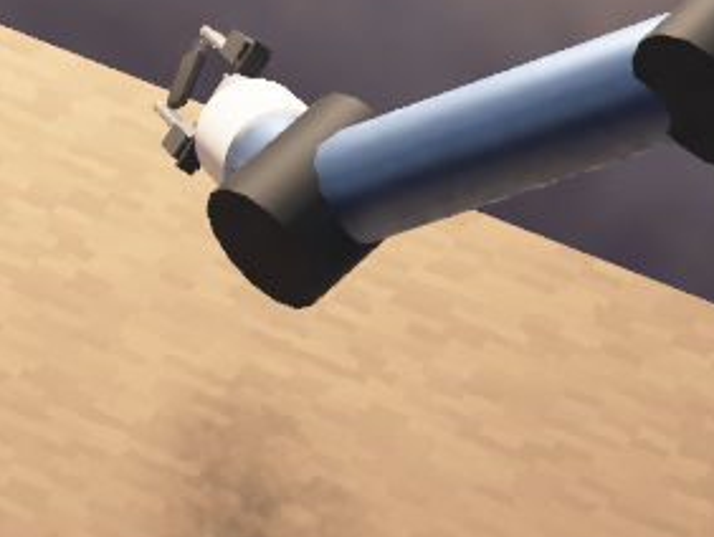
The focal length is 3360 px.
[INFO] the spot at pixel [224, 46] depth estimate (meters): 2.1
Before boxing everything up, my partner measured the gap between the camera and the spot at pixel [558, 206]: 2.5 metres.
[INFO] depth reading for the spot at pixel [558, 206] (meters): 2.5
